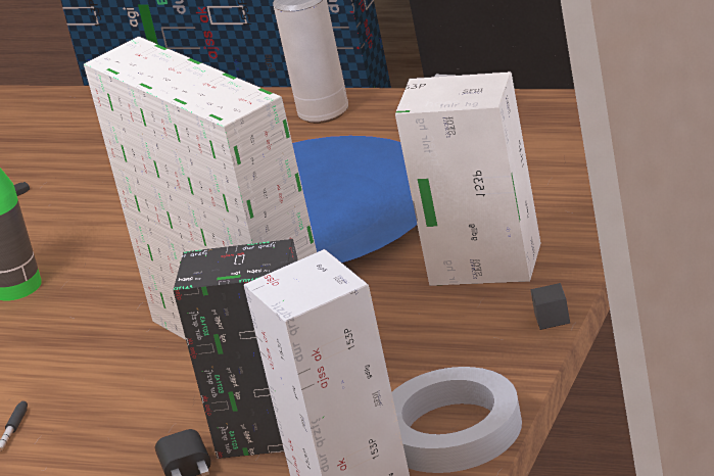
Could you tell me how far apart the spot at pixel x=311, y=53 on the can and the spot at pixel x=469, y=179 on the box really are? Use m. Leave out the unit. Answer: 0.39
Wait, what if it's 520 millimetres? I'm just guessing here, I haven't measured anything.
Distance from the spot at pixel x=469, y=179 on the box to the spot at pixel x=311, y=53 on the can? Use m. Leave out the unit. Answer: 0.39
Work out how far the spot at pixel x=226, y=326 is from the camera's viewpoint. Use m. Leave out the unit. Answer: 1.99
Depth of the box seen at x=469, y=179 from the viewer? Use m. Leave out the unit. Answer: 2.16
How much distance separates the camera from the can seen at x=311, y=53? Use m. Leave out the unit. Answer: 2.5
